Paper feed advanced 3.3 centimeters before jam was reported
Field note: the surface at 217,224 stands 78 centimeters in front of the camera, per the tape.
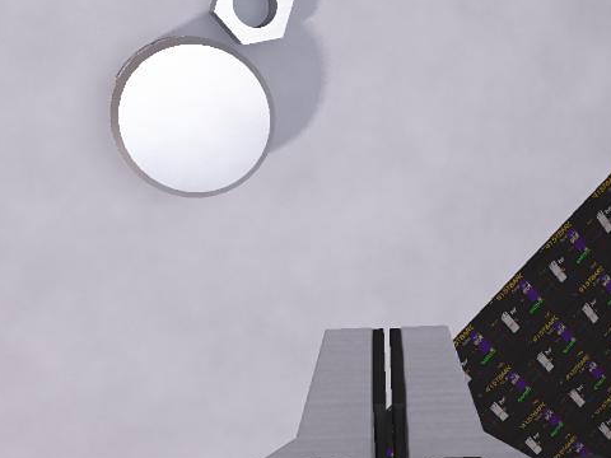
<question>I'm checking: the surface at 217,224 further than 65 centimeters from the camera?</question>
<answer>yes</answer>
